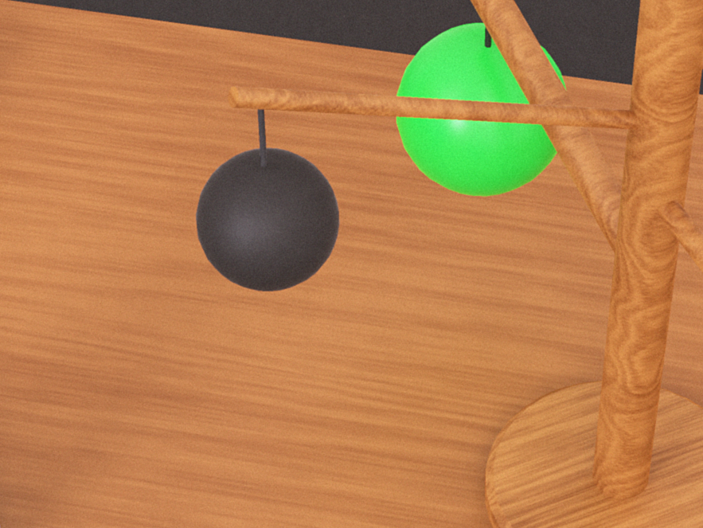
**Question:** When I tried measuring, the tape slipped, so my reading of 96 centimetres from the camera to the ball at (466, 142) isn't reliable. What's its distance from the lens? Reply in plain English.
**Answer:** The camera is separated from the ball at (466, 142) by 82.3 centimetres.

